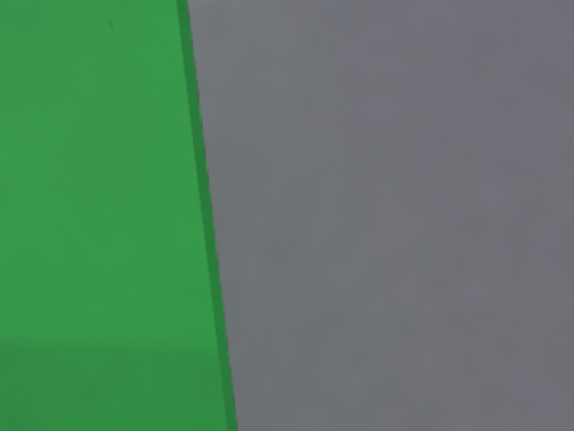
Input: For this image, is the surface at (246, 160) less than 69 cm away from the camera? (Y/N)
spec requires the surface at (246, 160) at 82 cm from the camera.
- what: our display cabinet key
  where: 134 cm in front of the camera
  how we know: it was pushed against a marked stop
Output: N.
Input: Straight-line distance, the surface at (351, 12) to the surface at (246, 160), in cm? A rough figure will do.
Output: Around 18 cm.
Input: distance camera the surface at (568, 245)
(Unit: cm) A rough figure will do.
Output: About 108 cm.
